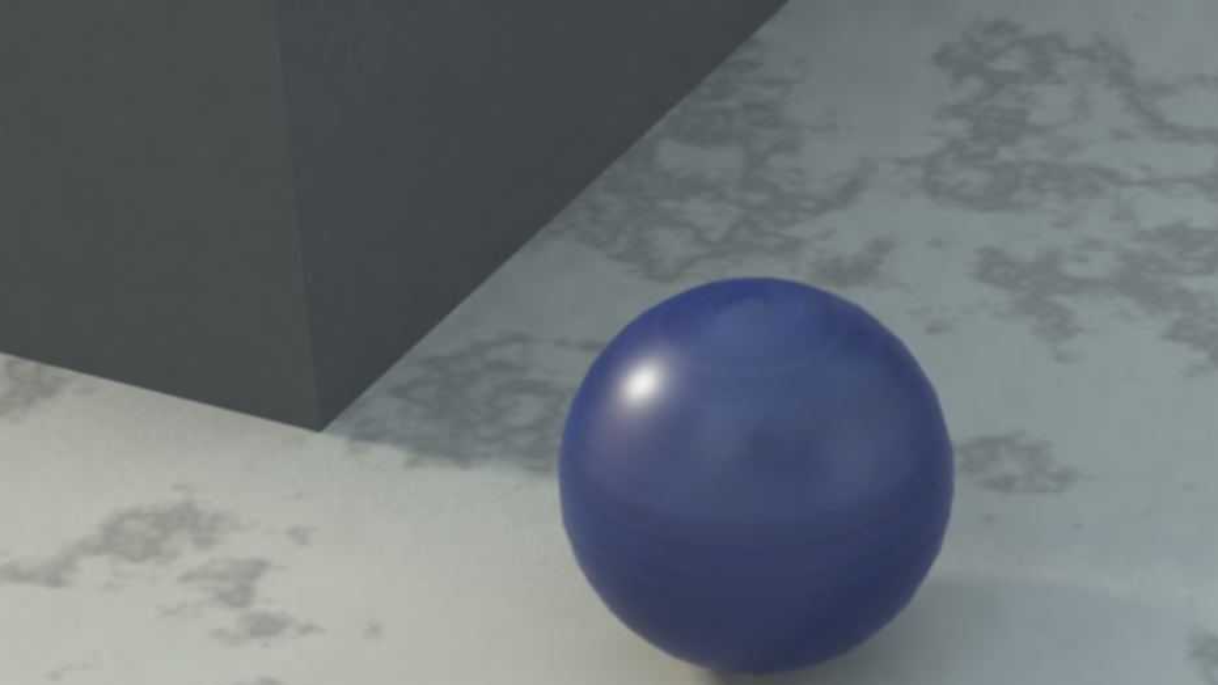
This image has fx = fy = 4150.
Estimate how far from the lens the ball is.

42.7 cm.

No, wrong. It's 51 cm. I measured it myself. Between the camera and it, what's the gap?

51 cm.

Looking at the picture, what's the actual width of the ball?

5 cm.

